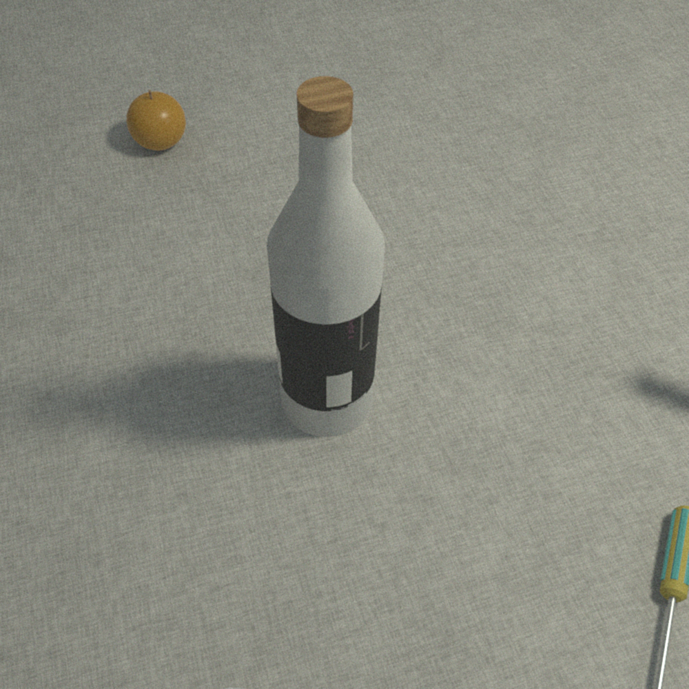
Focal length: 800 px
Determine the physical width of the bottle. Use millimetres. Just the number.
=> 73
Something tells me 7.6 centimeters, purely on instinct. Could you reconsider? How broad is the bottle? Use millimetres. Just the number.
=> 73
